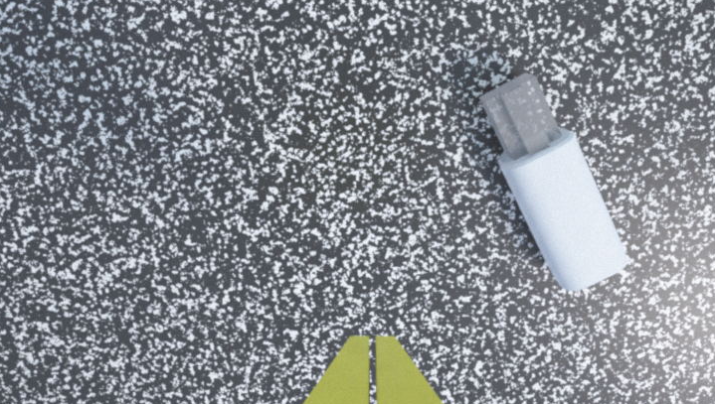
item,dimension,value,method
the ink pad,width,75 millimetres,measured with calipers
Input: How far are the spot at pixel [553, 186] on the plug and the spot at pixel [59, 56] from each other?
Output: Roughly 112 millimetres
